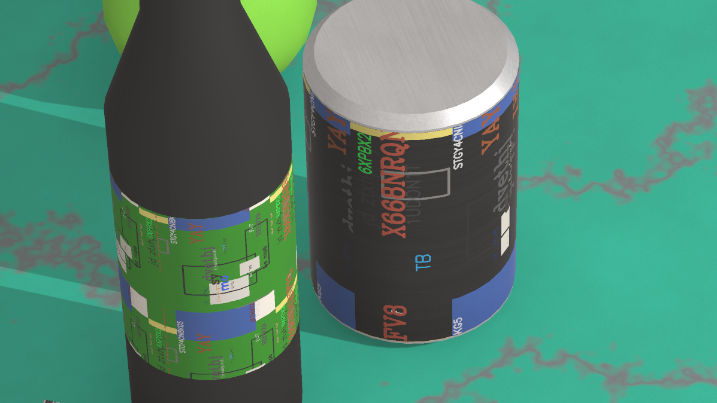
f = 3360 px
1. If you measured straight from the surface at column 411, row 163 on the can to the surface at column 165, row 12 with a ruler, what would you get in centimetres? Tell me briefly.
Straight line: 12.8 centimetres.
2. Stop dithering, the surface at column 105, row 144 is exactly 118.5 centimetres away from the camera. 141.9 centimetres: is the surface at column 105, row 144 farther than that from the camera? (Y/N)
N.
